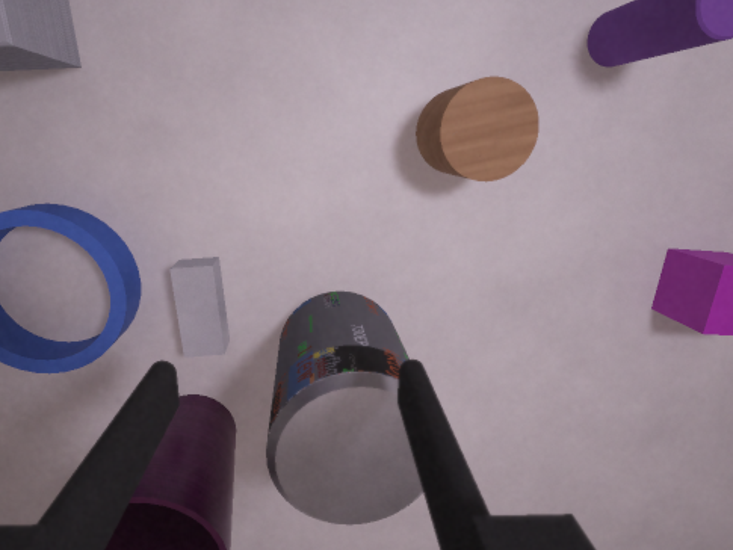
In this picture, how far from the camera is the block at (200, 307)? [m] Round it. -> 0.25 m
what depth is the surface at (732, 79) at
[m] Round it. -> 0.28 m
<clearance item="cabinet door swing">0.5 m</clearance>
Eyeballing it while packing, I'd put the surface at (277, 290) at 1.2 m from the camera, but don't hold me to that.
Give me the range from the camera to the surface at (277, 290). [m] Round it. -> 0.28 m
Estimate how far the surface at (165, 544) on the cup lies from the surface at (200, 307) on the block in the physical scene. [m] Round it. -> 0.13 m
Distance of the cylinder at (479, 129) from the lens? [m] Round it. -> 0.22 m
